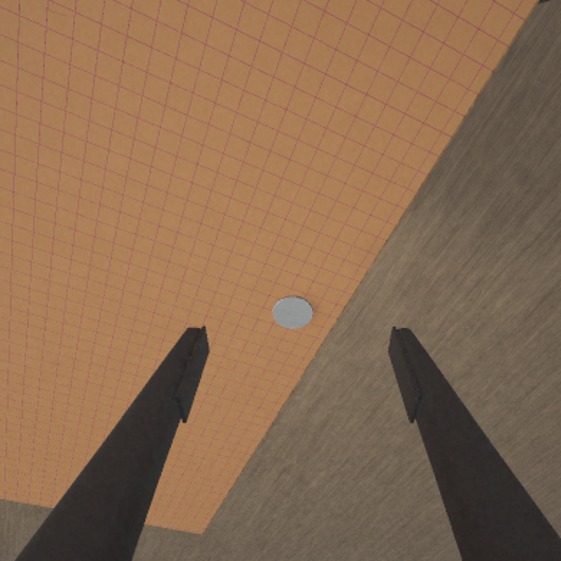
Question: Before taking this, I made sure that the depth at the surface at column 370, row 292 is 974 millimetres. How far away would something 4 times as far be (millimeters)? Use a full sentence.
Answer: Going by the figure you gave, it's 3896 millimetres.

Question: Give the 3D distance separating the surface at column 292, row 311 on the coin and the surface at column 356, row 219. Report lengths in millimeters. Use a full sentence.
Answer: The direct distance between the surface at column 292, row 311 on the coin and the surface at column 356, row 219 works out to 49 millimetres.

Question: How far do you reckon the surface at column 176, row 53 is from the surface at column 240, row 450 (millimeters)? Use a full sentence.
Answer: The distance from the surface at column 176, row 53 to the surface at column 240, row 450 is 201 millimetres.

